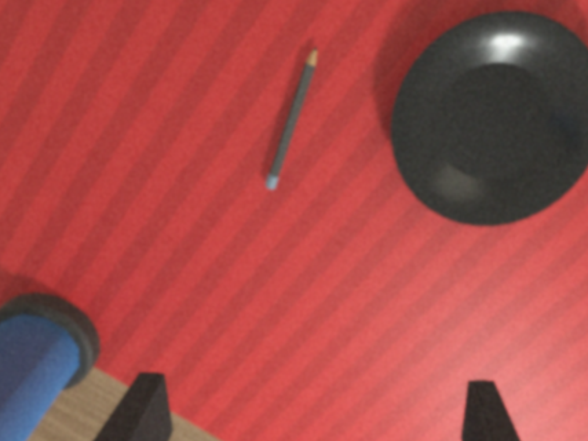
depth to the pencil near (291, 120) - 39 centimeters
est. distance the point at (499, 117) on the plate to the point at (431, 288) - 14 centimeters
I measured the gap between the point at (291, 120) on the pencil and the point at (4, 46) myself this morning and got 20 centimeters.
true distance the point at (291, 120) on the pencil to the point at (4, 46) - 20 centimeters
